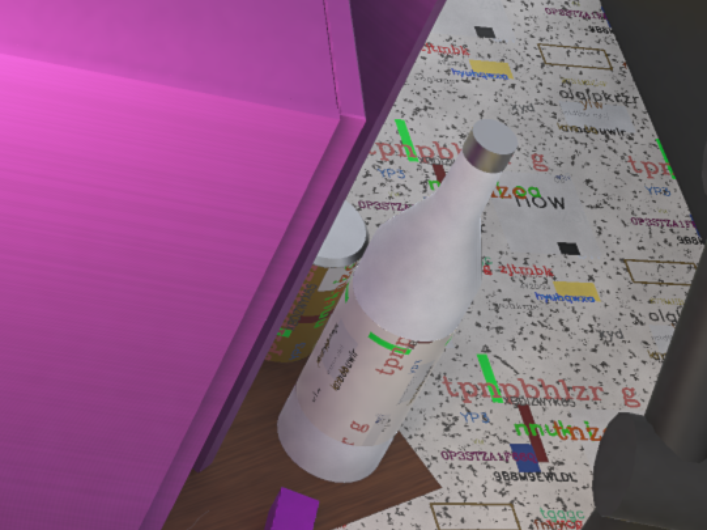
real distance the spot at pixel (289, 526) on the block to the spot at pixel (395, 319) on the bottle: 15 cm.
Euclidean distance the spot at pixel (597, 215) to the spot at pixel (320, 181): 82 cm.
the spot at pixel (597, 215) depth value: 216 cm.
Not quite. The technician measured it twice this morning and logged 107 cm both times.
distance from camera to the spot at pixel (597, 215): 107 cm.
